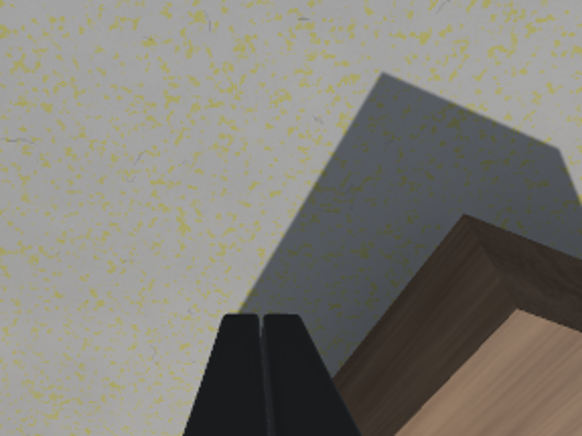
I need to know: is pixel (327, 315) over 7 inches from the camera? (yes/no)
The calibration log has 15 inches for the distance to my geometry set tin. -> Yes.
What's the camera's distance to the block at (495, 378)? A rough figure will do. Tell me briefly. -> I'd estimate 7 inches.
